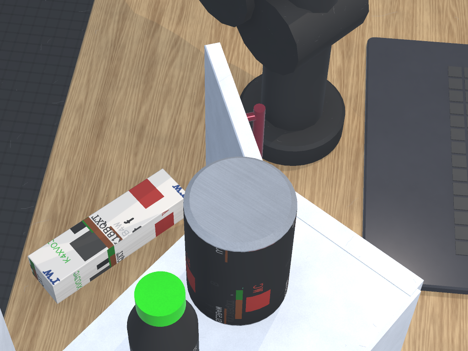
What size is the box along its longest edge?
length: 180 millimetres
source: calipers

180 millimetres.

